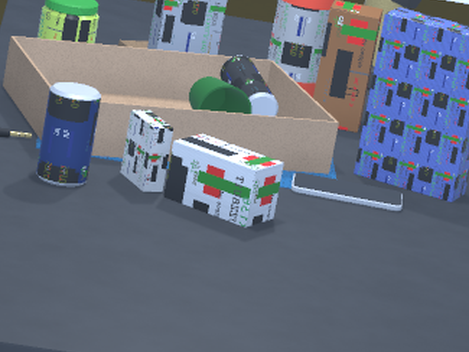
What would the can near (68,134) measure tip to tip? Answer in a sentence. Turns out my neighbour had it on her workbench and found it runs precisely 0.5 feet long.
Along its longest axis, the can near (68,134) measures 0.5 feet.
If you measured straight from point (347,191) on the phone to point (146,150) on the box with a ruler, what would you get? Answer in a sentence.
Going straight from point (347,191) on the phone to point (146,150) on the box covers 1.2 feet.
